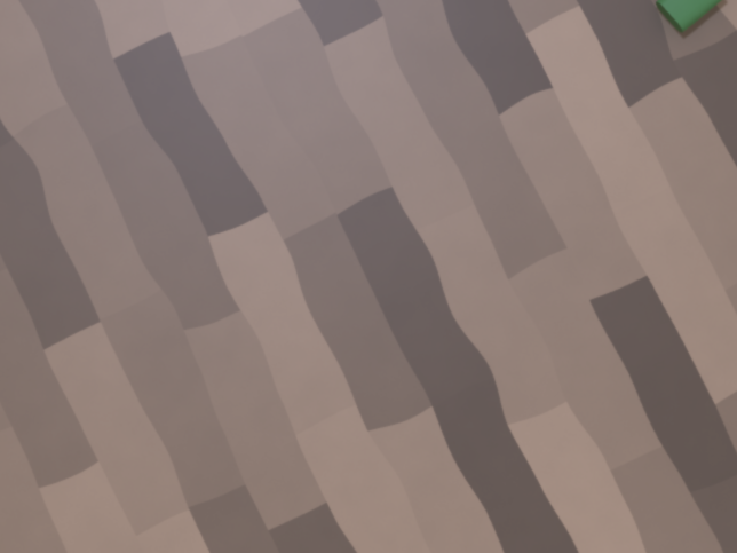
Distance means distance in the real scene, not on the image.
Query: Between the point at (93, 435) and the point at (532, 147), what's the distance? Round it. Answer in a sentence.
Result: The point at (93, 435) and the point at (532, 147) are 0.23 m apart.
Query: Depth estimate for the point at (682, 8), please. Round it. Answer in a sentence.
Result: The z-distance from the camera to the point at (682, 8) is 1.03 m.
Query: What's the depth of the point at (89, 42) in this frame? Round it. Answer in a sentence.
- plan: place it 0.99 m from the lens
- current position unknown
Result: The point at (89, 42) has a depth from the camera of 1.04 m.
